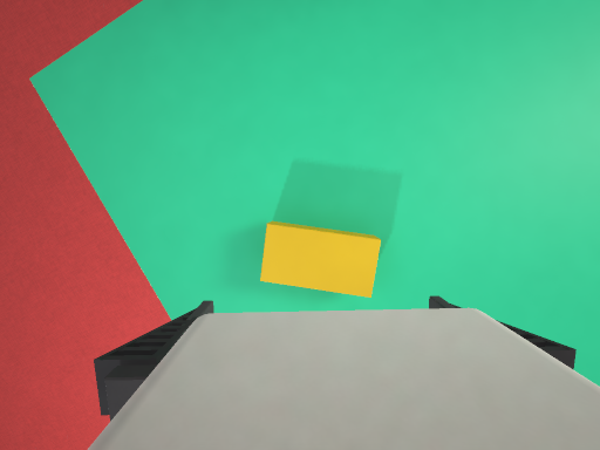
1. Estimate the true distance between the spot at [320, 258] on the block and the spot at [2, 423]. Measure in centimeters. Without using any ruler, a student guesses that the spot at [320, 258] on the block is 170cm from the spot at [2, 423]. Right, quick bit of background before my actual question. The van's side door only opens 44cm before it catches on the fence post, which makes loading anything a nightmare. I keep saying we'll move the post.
It comes to 232.1cm.
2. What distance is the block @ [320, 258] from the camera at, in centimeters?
About 19.8cm.
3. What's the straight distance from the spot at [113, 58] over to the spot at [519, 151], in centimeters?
Roughly 36.2cm.
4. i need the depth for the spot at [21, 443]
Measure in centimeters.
The camera is 136.8cm from the spot at [21, 443].
